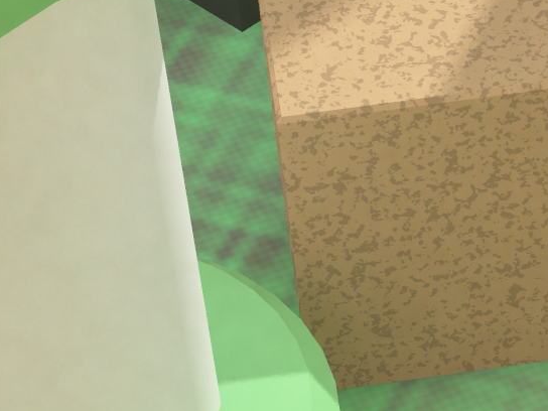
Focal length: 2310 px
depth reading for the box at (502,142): 36.4 centimetres.
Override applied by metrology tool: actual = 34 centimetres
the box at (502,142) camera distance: 34 centimetres.
